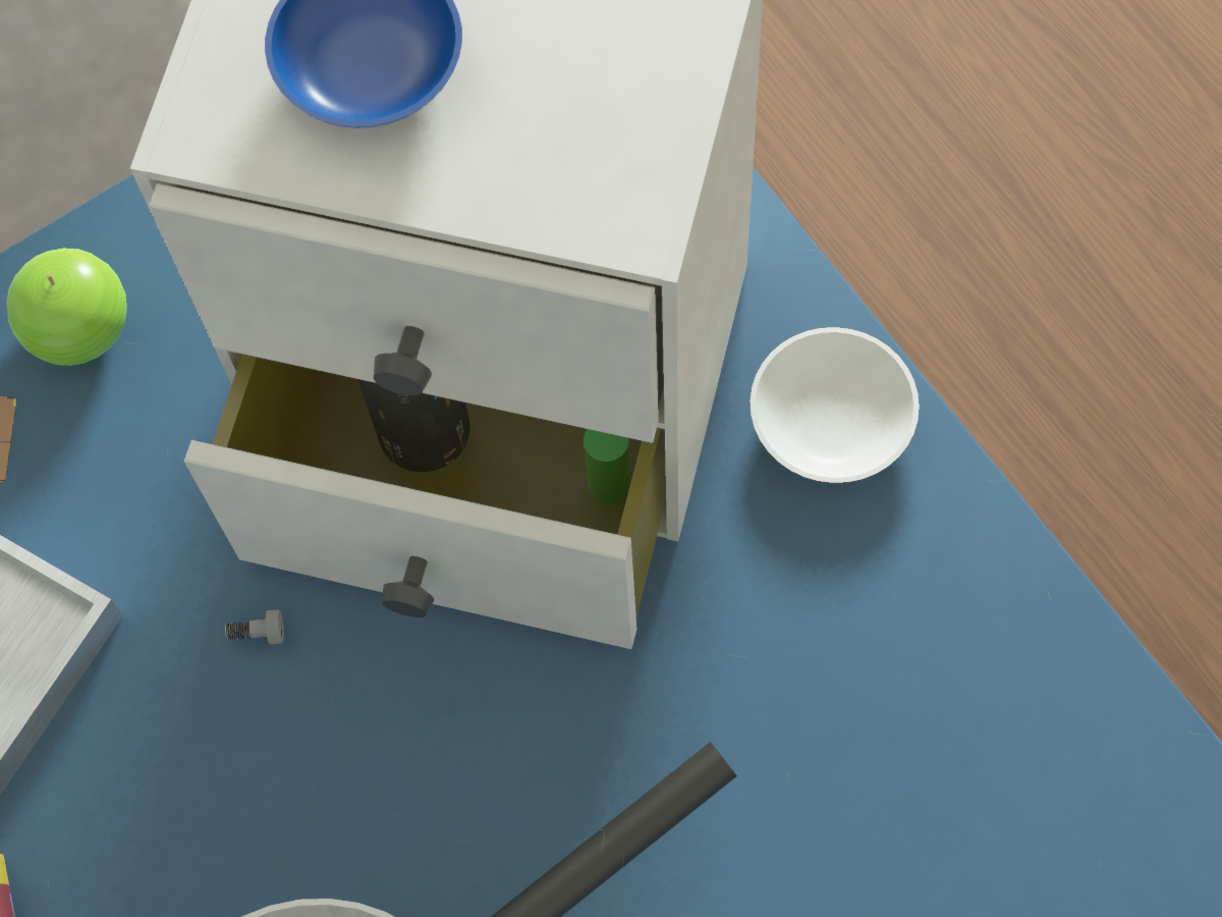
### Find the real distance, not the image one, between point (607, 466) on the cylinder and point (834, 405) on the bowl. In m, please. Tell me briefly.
Around 0.16 m.

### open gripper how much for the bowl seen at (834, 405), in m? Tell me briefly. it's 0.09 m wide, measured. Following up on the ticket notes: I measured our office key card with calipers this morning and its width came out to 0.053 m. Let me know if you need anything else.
0.09 m

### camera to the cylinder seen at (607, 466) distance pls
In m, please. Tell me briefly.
The depth is 1.16 m.

